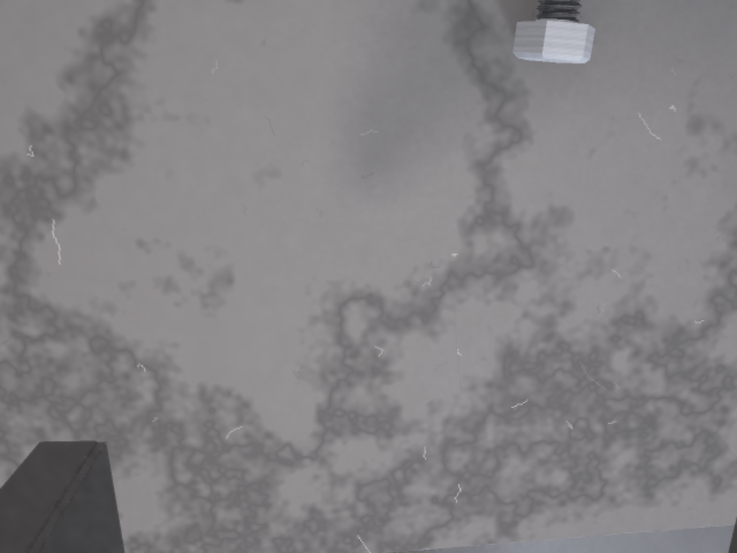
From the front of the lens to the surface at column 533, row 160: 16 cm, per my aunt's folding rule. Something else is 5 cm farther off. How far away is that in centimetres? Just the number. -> 21
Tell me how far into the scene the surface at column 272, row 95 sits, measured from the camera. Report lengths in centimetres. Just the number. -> 15.3
